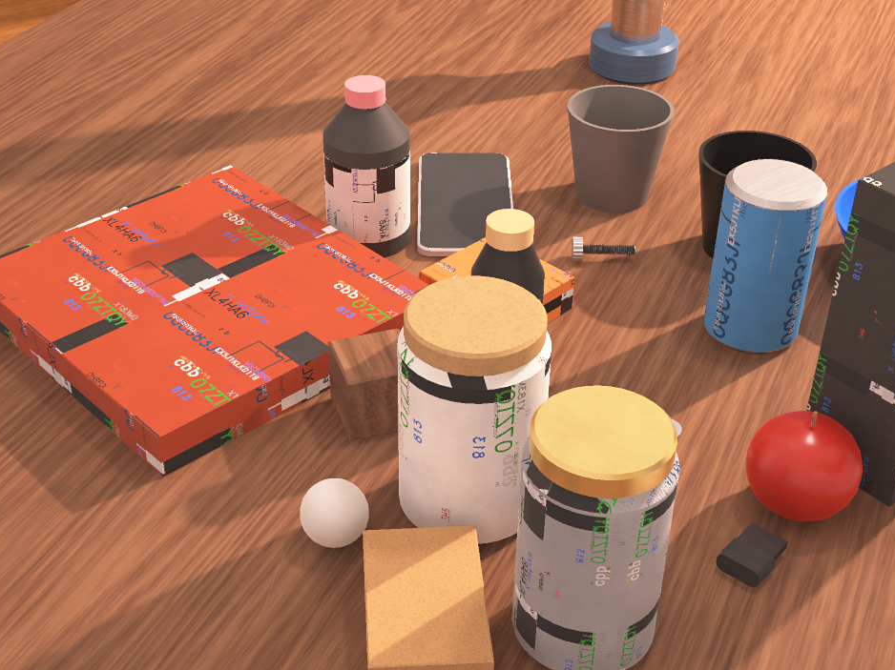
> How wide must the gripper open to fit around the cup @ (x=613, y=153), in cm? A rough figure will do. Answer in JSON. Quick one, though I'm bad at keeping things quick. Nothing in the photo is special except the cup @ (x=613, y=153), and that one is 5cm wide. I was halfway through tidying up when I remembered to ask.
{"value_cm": 5}
